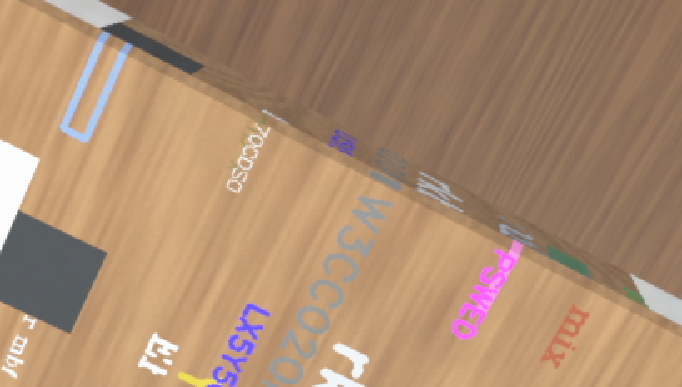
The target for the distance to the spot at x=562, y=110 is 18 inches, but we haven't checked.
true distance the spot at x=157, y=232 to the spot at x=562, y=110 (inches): 27
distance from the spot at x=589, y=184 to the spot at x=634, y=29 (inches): 5
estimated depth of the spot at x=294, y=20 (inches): 35
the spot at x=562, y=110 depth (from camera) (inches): 34
